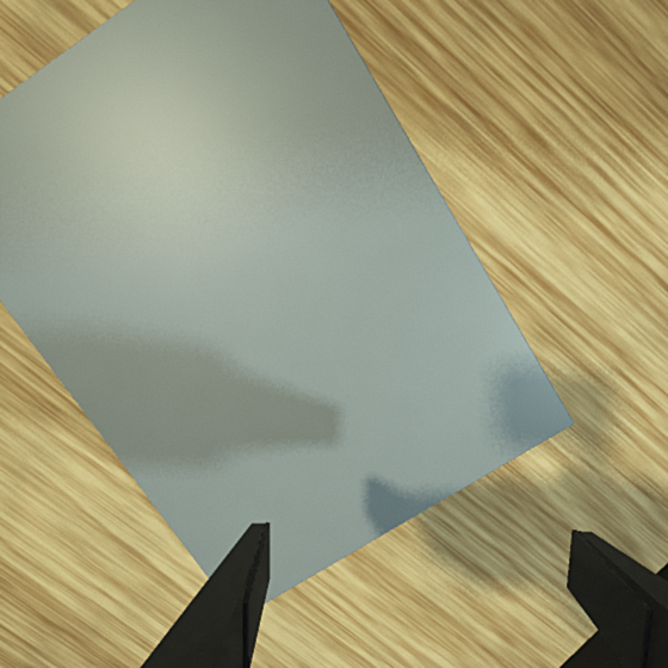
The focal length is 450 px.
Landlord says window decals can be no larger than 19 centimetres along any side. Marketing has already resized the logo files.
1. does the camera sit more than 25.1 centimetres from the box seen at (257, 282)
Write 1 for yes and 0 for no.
0
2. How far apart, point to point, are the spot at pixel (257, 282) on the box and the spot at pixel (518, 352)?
12 centimetres
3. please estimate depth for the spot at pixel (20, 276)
19.7 centimetres
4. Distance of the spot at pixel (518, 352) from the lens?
20.2 centimetres
